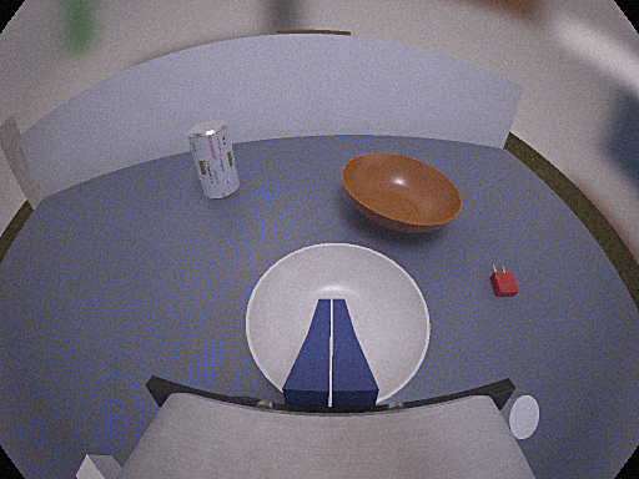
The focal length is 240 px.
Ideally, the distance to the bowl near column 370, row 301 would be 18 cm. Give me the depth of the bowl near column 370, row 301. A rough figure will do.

25 cm

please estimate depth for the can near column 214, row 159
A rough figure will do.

32 cm

